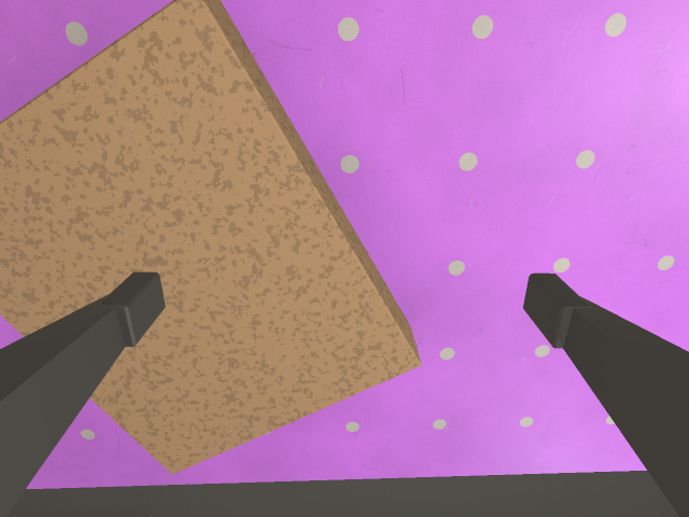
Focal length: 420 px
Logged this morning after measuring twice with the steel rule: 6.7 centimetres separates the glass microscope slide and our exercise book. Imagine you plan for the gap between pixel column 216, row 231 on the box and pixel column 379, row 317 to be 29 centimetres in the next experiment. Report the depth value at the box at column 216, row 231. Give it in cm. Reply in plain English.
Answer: The camera depth at the box at column 216, row 231 is 15.6 centimetres.
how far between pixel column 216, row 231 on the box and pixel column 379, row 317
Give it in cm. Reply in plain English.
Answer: Pixel column 216, row 231 on the box and pixel column 379, row 317 are 7.2 centimetres apart.
